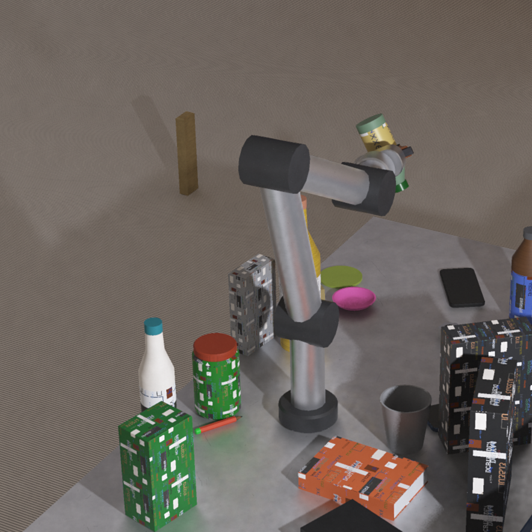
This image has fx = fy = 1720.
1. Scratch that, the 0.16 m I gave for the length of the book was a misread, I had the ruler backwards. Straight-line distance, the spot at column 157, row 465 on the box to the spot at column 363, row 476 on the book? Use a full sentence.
The direct distance between the spot at column 157, row 465 on the box and the spot at column 363, row 476 on the book works out to 0.34 m.
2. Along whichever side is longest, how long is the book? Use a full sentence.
Along its longest axis, the book measures 0.18 m.
